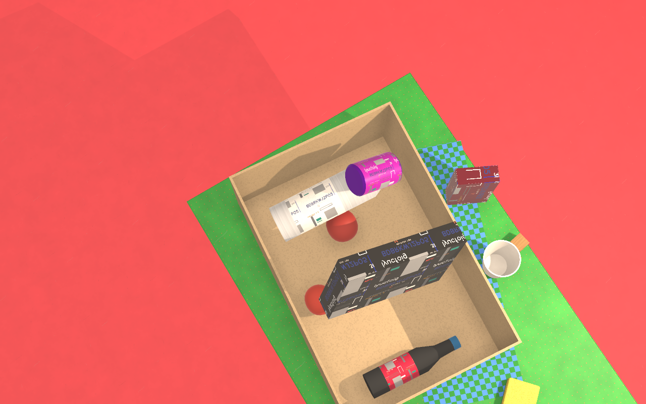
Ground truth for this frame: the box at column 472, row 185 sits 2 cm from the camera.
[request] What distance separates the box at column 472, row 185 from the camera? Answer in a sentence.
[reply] It looks closer to 2.01 m, so I'd double-check that 2 cm.
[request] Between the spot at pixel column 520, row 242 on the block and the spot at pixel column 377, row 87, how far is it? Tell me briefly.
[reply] Approximately 1 m.
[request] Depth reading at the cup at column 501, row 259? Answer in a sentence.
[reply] It's roughly 2.13 m from the lens.
